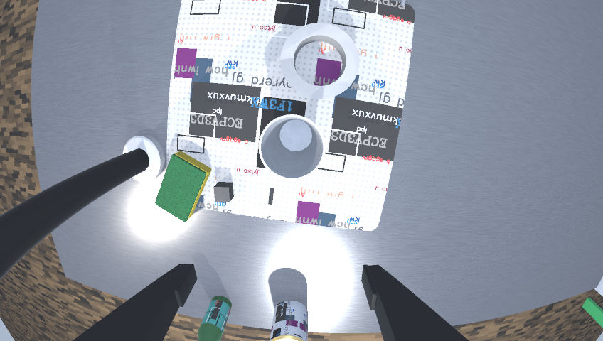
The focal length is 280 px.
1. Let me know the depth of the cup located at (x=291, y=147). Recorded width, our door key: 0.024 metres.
I'd estimate 0.454 metres.
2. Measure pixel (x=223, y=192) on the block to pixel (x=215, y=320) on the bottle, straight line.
~0.267 metres
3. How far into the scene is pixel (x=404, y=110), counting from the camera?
It's roughly 0.435 metres from the lens.
